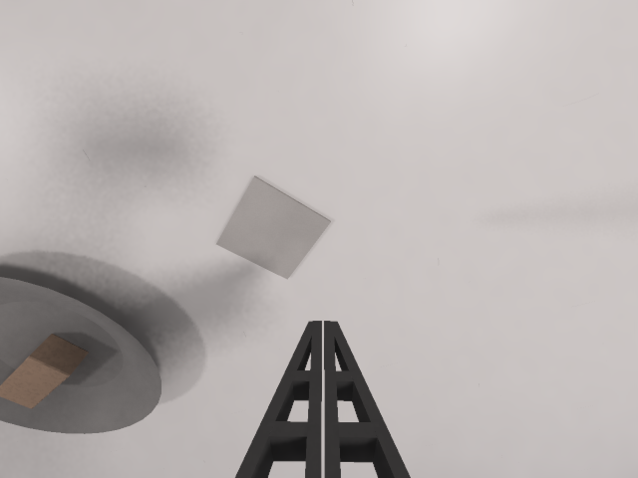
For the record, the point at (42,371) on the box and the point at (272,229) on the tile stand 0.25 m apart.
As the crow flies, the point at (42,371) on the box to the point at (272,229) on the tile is 0.25 m.
